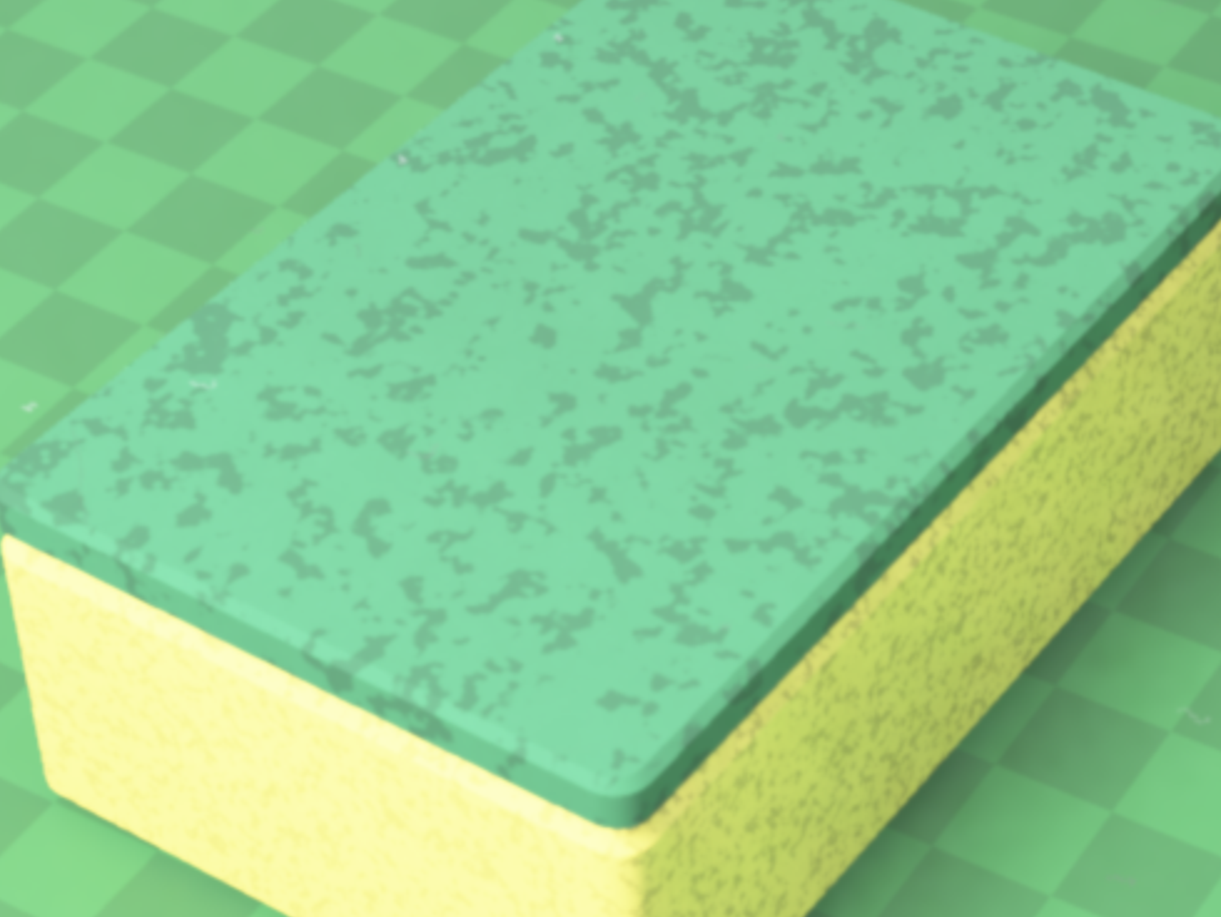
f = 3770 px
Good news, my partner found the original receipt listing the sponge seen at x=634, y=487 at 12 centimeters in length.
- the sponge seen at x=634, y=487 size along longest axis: 12 centimeters.
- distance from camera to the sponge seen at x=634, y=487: 35 centimeters.
